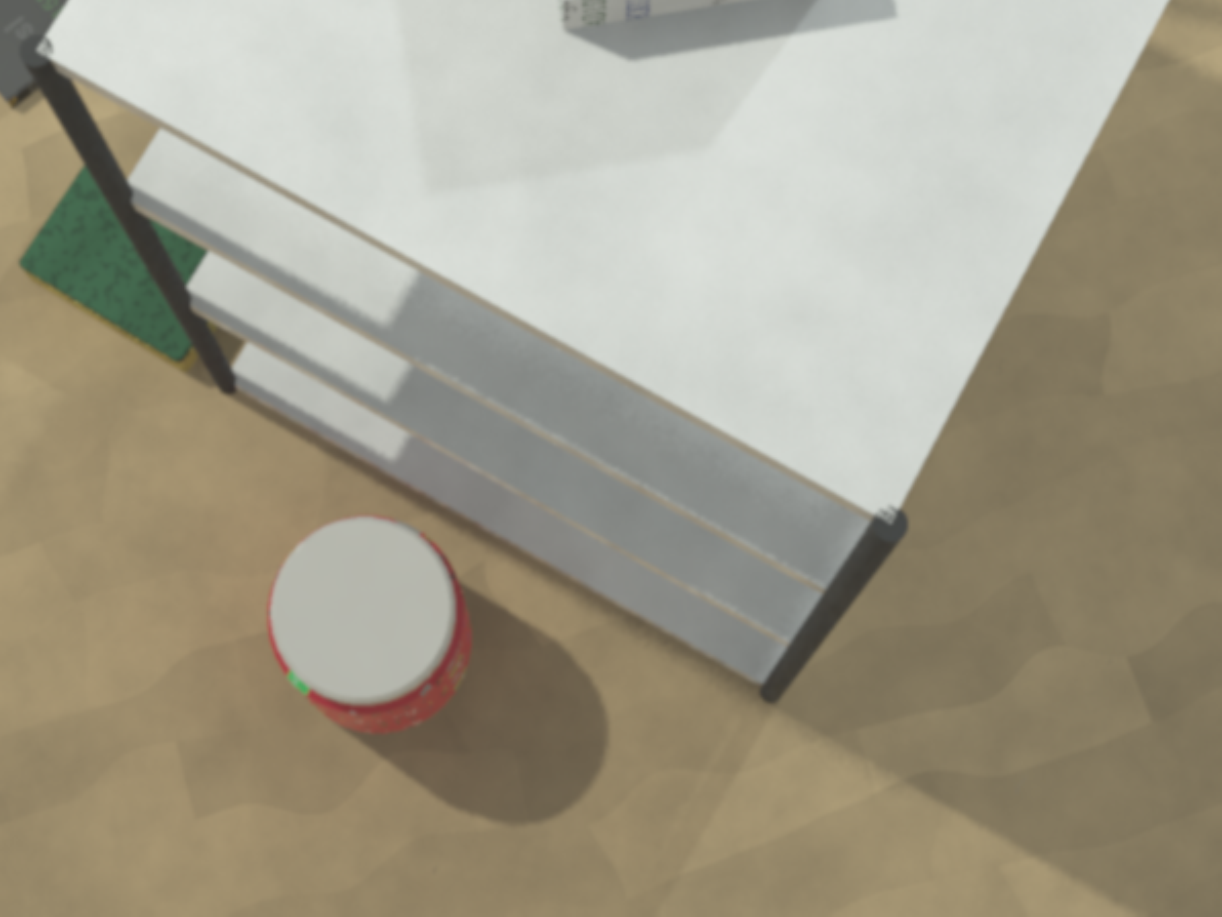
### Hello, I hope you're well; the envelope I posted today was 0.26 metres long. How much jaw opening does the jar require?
Roughly 0.08 metres.

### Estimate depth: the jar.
Roughly 1.22 metres.

